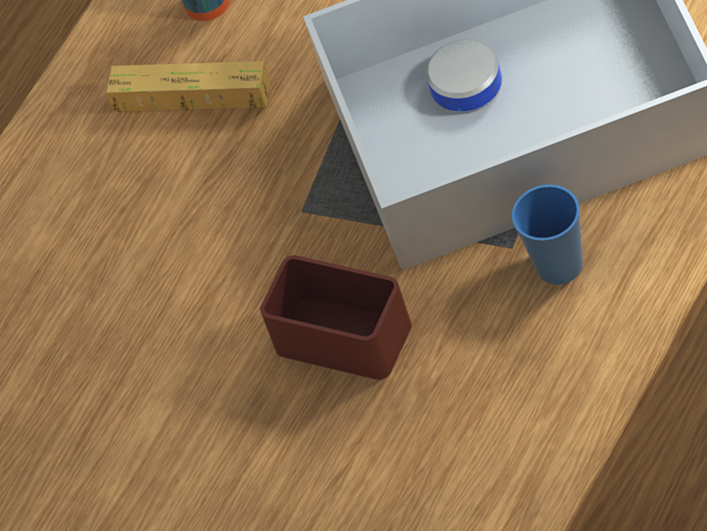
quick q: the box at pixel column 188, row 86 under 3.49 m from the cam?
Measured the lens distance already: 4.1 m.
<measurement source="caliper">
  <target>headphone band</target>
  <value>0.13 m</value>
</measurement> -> no
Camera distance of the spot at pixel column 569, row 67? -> 4.05 m
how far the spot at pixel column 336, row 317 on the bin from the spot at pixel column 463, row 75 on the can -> 0.33 m
